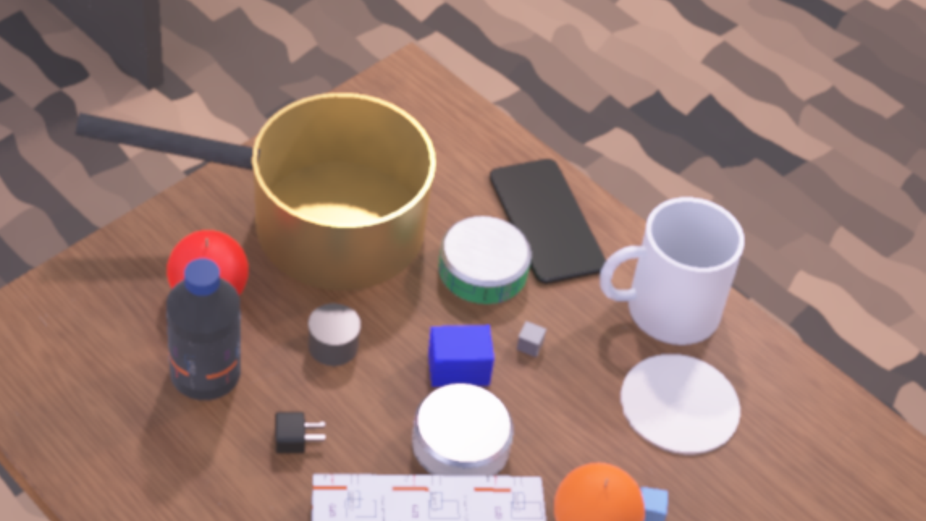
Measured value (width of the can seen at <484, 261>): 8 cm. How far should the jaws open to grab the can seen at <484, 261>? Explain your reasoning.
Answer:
Physical size ~ 8.0 cm (your figure)
There's nothing to calculate: the width is 8.0 cm.
